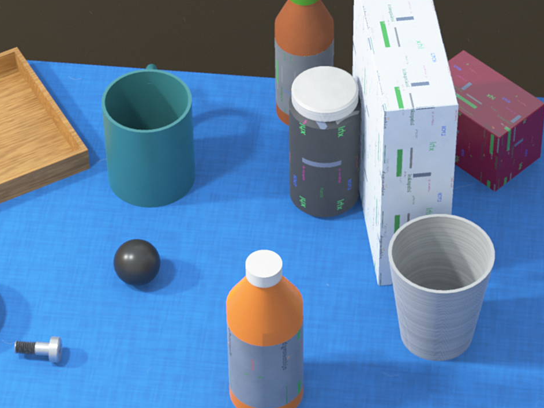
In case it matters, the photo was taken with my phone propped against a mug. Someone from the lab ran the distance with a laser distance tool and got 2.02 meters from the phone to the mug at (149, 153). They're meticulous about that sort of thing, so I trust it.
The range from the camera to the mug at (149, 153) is 2.02 meters.
